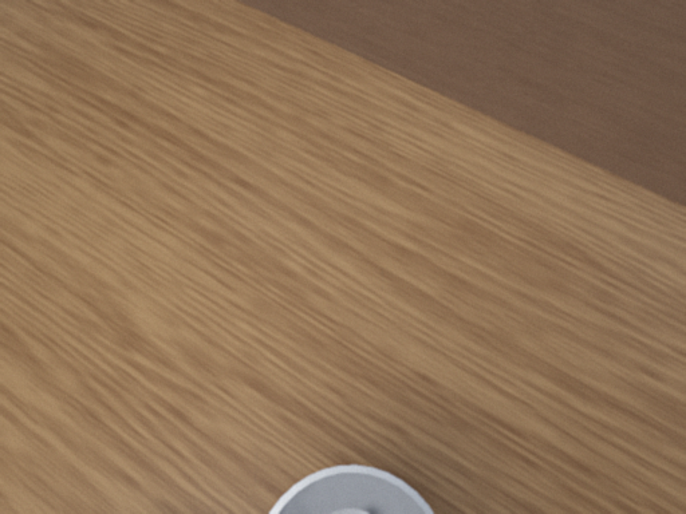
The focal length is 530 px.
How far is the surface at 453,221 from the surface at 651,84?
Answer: 166.4 cm
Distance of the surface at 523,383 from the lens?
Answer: 35.9 cm
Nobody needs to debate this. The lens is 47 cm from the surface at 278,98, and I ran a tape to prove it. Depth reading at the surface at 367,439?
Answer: 34 cm
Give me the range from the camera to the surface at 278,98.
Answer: 47 cm
